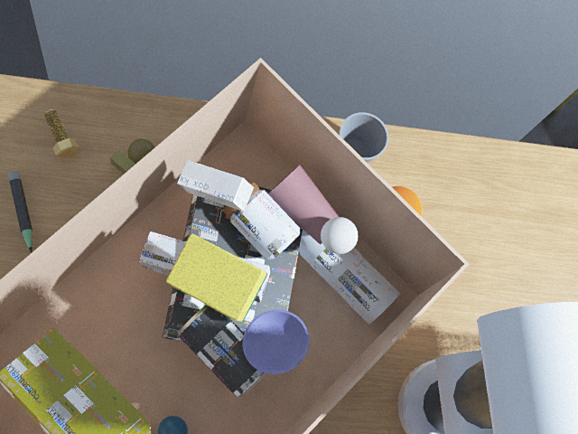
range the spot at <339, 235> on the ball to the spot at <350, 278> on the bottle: 5 inches.
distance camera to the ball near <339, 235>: 49 inches.
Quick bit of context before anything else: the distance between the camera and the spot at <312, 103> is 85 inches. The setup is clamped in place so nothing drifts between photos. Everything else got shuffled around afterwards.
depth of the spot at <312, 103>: 85 inches.
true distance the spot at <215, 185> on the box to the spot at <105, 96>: 14 inches.
